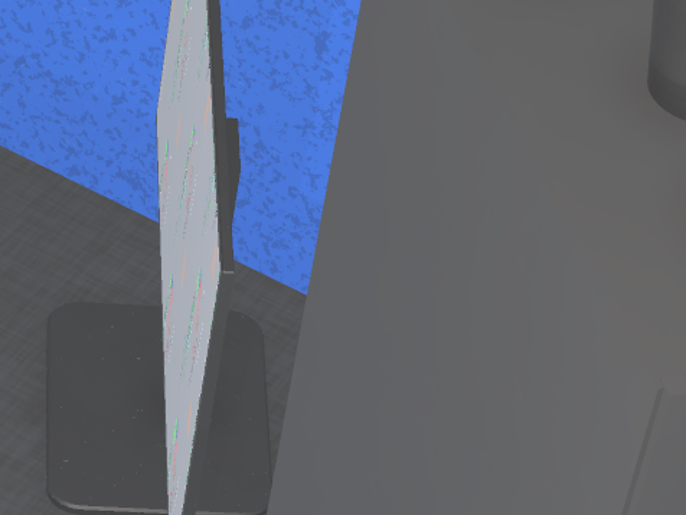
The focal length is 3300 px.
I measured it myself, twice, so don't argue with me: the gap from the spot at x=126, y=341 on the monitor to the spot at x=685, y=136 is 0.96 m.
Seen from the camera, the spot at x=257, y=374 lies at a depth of 3.1 m.
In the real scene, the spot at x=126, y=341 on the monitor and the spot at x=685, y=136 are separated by 0.96 m, point to point.
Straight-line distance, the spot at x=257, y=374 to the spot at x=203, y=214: 0.45 m.
